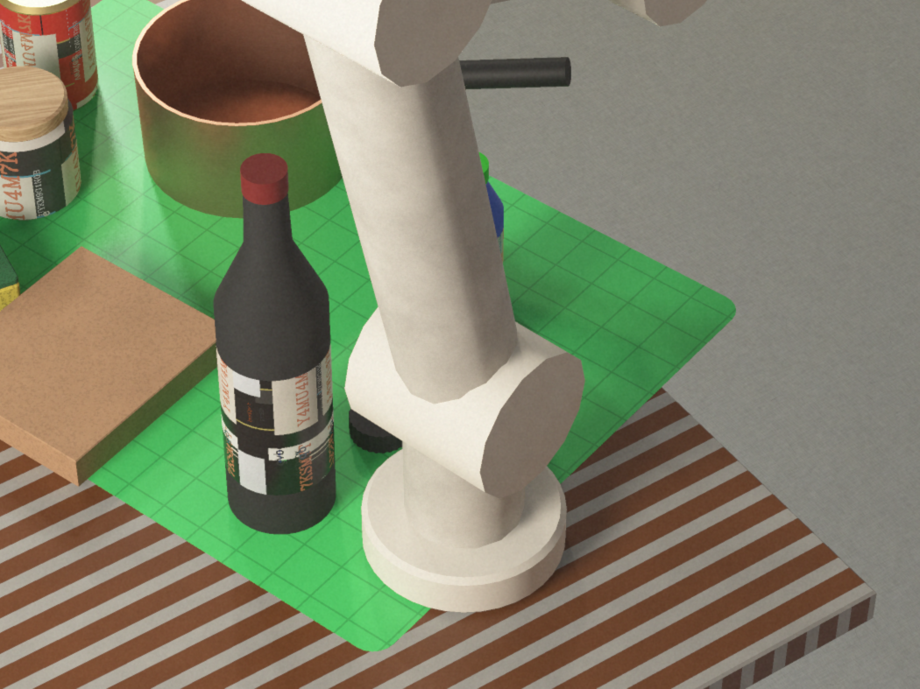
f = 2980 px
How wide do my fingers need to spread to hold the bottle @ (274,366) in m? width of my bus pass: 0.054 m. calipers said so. 0.07
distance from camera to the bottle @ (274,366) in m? 1.94
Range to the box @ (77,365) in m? 2.14
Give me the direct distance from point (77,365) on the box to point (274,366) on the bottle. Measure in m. 0.25
